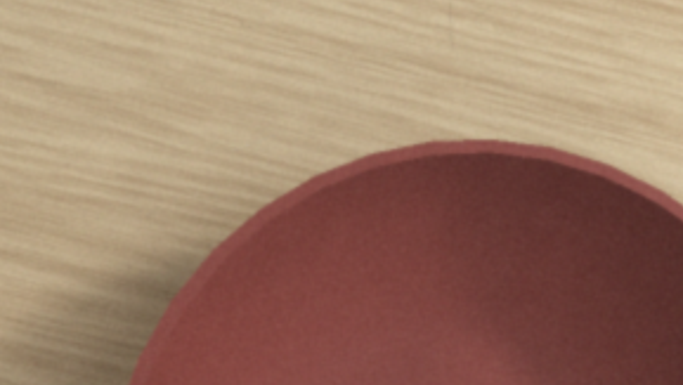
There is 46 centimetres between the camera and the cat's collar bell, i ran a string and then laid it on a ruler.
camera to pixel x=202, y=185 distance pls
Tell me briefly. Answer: Roughly 24.1 centimetres.
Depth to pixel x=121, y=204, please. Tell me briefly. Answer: 23.9 centimetres, roughly.
